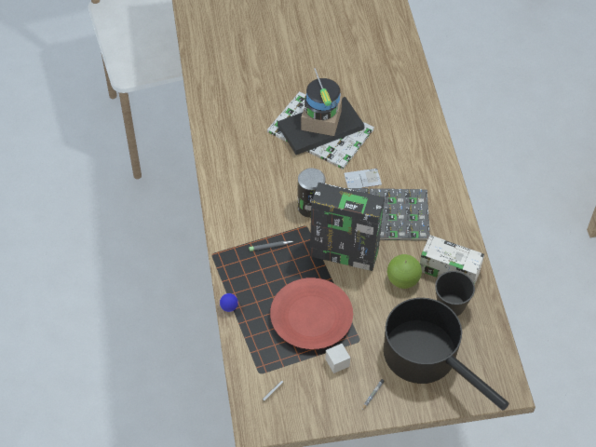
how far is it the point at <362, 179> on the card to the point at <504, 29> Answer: About 1.66 metres
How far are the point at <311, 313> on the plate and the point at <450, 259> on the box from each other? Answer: About 0.35 metres
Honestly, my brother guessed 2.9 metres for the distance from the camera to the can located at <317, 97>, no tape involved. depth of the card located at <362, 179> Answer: About 2.88 metres
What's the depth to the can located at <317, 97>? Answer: About 2.84 metres
